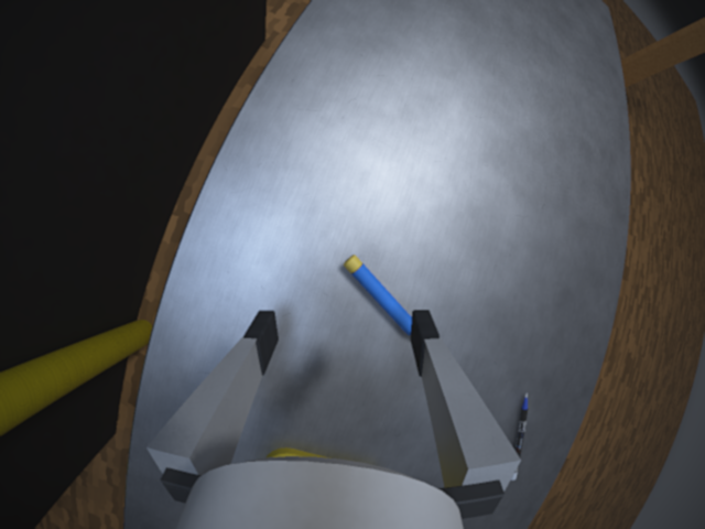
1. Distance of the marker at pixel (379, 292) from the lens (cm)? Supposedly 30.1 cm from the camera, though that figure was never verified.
25
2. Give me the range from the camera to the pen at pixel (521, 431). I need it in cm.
29.2
